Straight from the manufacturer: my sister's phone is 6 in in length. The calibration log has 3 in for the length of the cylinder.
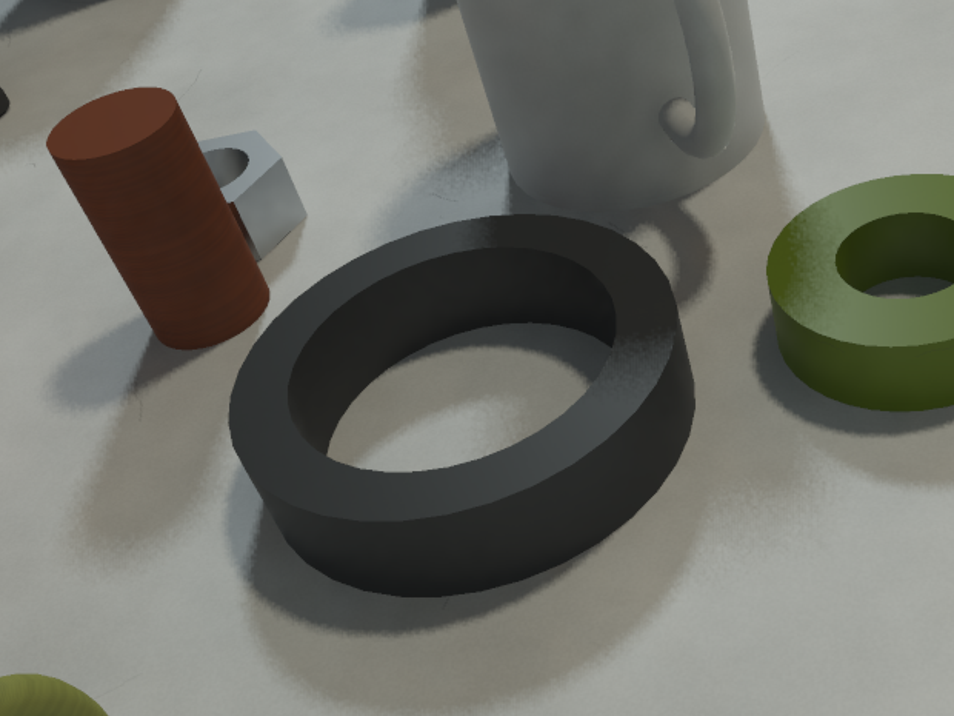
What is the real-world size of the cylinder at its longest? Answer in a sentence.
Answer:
The stated value is 3 in.
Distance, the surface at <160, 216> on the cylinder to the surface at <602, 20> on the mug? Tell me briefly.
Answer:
5 in
